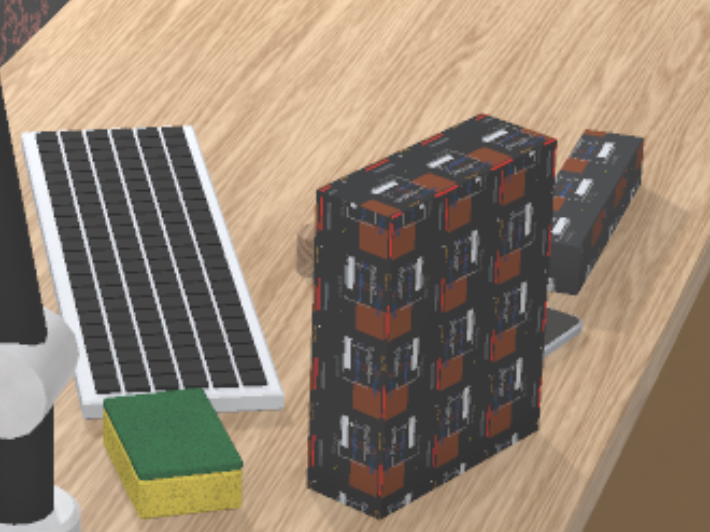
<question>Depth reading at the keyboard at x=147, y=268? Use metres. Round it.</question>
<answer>2.4 m</answer>
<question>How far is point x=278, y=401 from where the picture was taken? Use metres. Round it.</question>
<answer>2.3 m</answer>
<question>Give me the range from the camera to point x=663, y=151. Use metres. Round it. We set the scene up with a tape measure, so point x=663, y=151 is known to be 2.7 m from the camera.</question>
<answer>2.7 m</answer>
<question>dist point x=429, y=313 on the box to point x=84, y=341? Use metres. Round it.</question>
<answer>0.3 m</answer>
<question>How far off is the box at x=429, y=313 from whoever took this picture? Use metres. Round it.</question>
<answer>2.1 m</answer>
